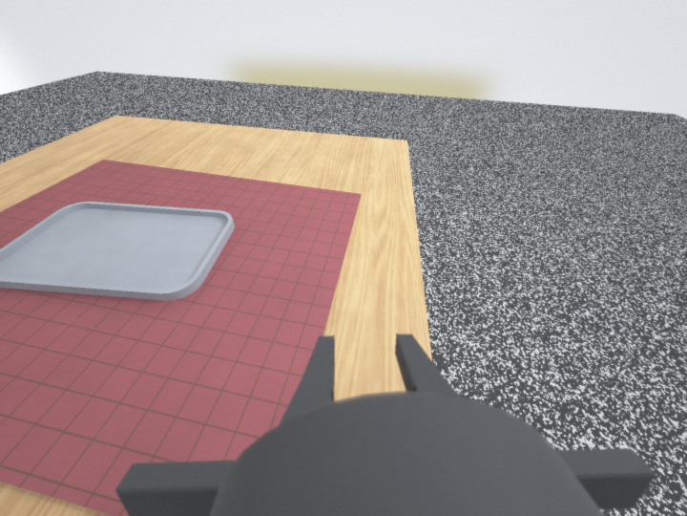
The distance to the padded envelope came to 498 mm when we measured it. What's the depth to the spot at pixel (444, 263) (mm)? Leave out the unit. 1418
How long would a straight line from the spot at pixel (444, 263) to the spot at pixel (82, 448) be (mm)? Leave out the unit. 1452
